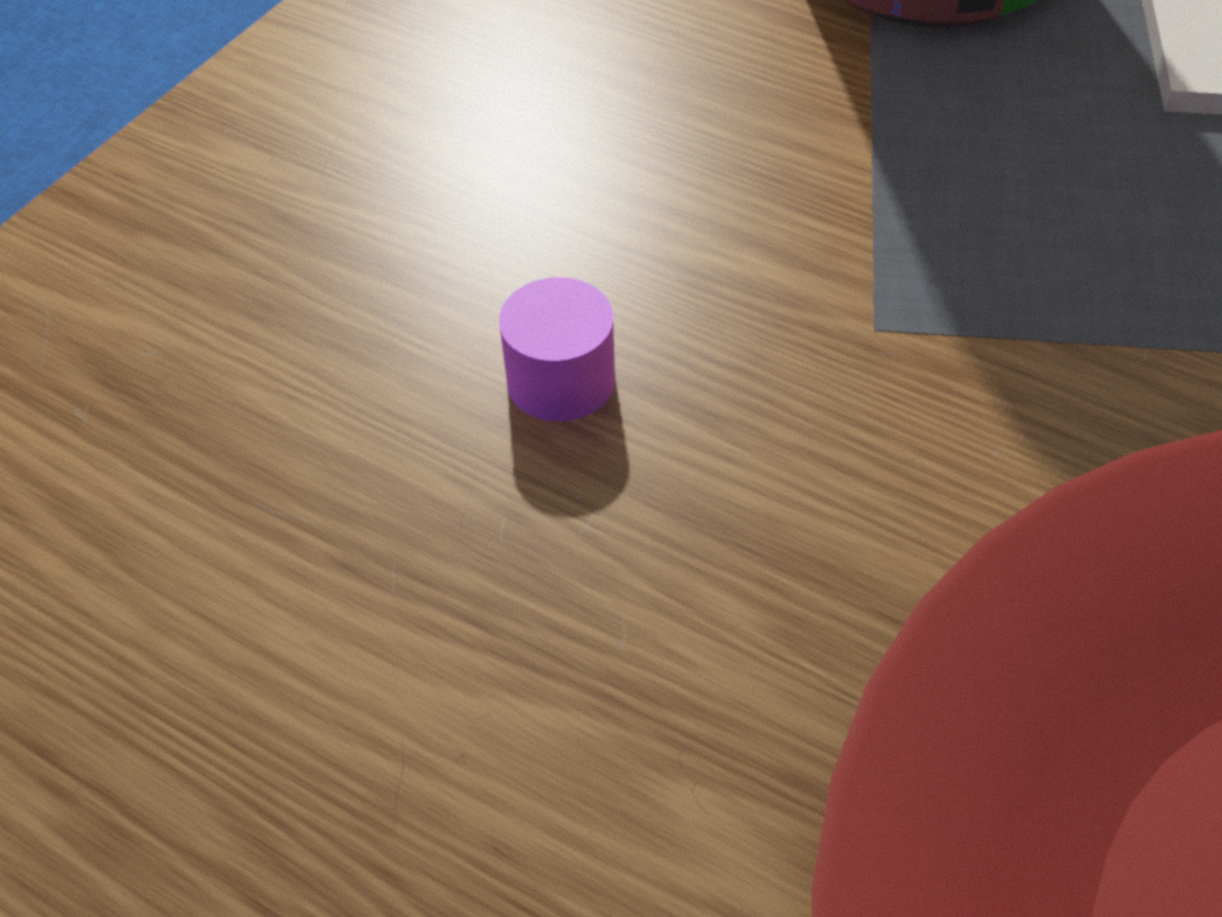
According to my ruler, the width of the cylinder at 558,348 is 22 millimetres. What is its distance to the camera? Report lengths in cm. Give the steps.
Actual size = 2.2 cm (from the question)
Edge pixels: (503, 352), (613, 345)
Size in pixels = sqrt((613 - 503)^2 + (352 - 345)^2) = 110 px
Focal length: about 1390 px
Distance = focal length * actual size / size in pixels = 1390 * 2.2 / 110 = 27.8 cm
